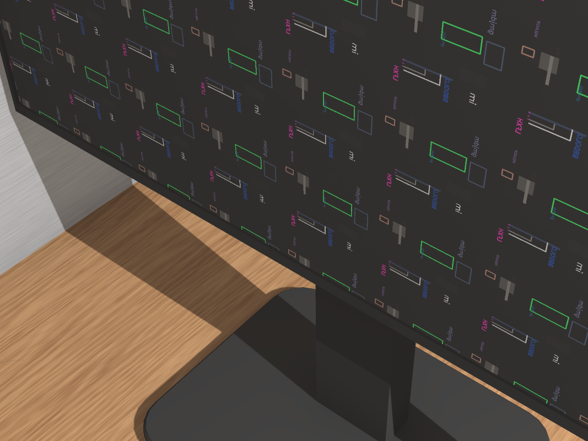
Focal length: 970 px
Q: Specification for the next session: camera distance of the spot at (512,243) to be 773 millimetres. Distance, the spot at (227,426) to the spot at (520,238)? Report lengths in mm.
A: About 275 millimetres
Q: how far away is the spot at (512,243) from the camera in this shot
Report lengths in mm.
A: About 419 millimetres
